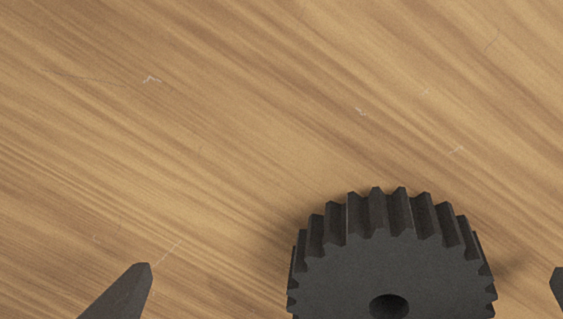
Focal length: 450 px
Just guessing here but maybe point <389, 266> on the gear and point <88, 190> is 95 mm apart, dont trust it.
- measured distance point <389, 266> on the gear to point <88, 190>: 76 mm
